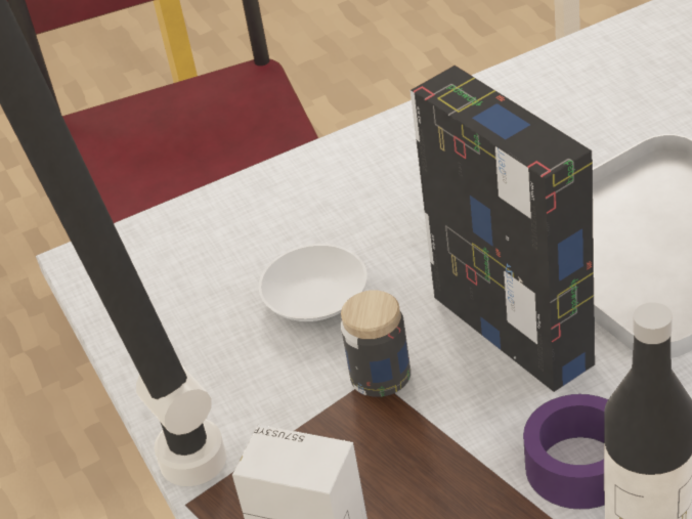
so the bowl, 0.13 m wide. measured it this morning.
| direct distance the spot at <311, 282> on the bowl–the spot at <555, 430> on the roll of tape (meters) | 0.4 |
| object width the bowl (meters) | 0.13 |
